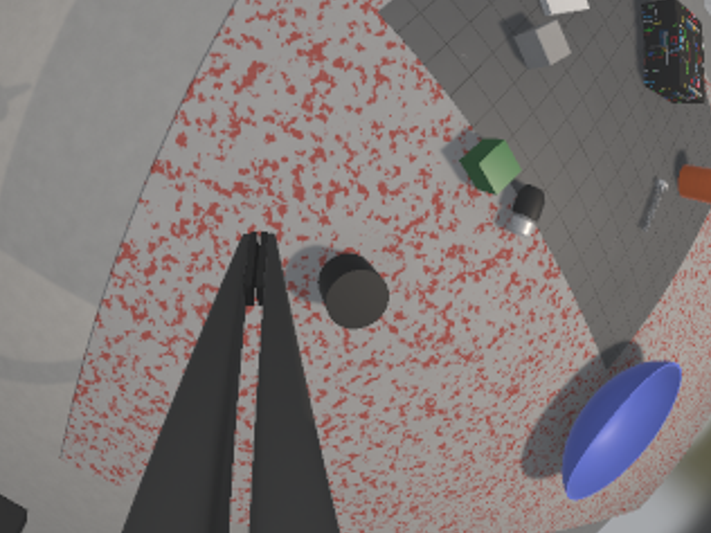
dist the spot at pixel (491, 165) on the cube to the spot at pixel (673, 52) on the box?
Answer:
9.4 inches
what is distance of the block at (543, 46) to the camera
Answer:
7.9 inches
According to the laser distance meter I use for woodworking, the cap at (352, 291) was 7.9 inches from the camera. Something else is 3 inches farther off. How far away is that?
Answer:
10.9 inches
